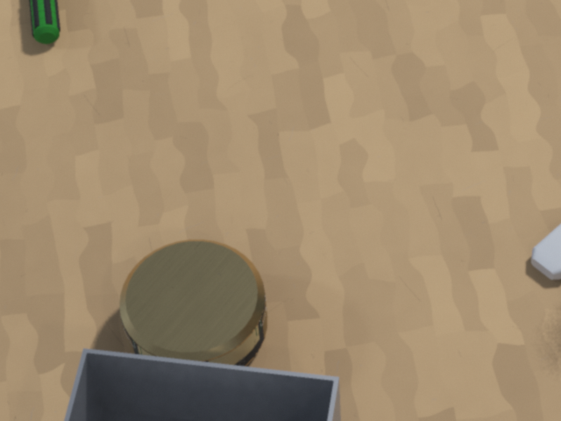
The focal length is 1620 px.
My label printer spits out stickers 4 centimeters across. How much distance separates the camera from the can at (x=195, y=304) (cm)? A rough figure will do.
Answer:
Roughly 94 centimeters.
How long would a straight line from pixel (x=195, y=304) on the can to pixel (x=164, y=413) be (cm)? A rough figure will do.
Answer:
Roughly 6 centimeters.
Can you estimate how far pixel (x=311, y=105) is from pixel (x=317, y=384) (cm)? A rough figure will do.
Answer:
Roughly 25 centimeters.
